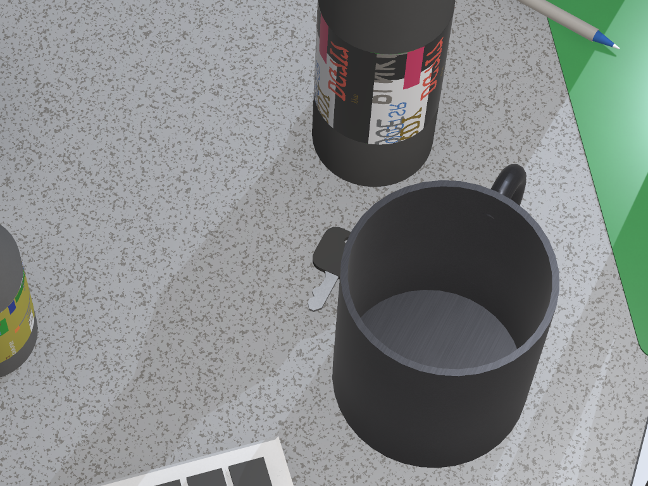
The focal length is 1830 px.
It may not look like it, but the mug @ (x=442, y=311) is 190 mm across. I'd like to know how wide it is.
190 mm.
